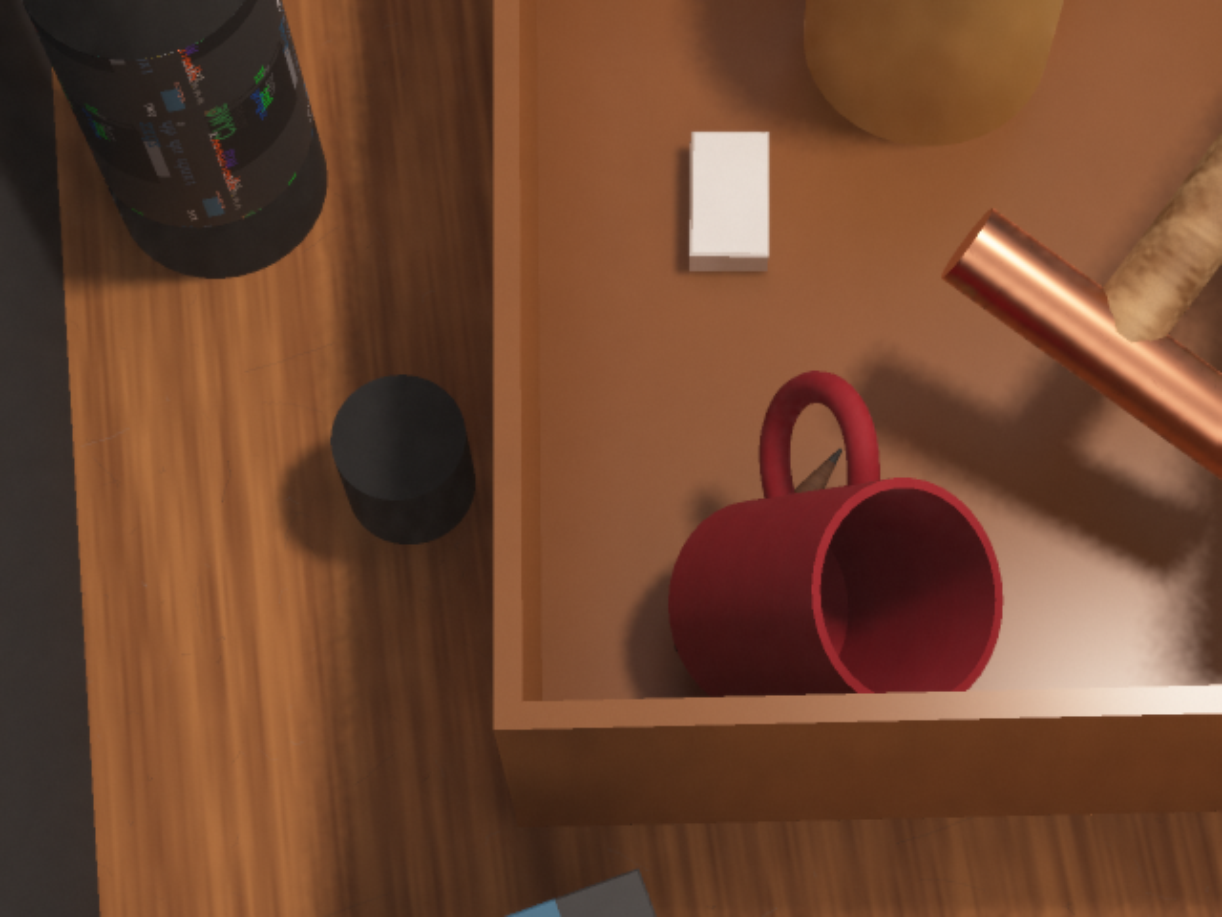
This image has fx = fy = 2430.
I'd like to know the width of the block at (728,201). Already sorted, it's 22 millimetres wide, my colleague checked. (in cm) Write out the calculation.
True size = 2.2 cm (your figure)
No estimate is needed, so the answer is 2.2 cm.
